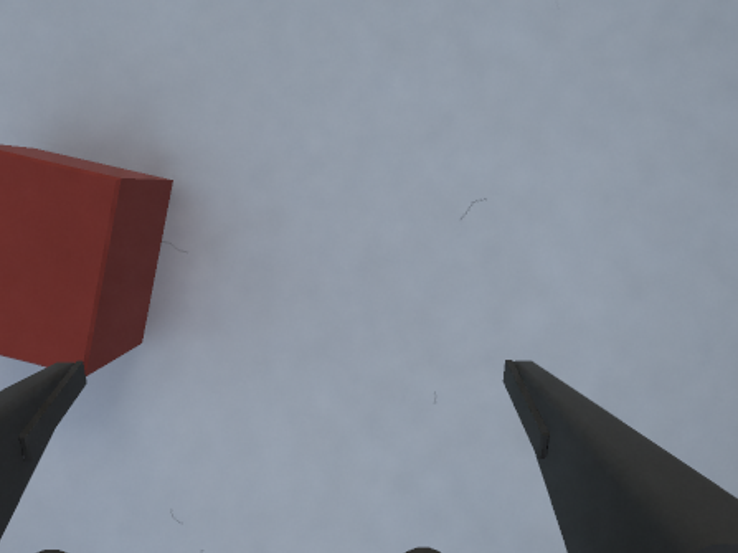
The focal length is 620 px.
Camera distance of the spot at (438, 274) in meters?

0.171

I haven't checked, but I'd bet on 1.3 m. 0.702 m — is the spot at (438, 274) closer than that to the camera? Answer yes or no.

Yes.

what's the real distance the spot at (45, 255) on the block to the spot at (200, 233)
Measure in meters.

0.043

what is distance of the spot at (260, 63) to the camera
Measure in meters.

0.165

